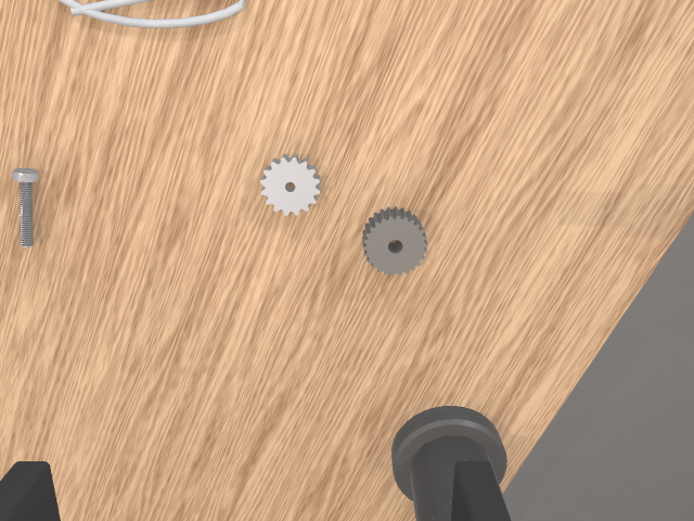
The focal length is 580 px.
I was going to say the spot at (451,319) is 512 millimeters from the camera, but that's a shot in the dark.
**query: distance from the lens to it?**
429 millimeters

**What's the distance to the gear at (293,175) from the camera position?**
376 millimeters

